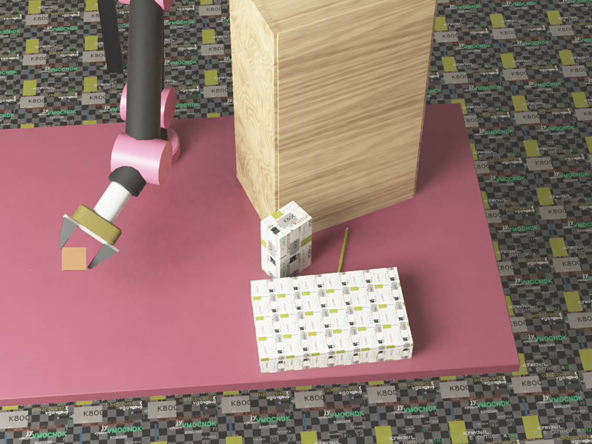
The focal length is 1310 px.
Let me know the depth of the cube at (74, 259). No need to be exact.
2.6m from the camera.

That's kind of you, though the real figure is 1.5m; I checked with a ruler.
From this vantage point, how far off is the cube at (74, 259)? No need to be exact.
Based on your figure, 1.5m.

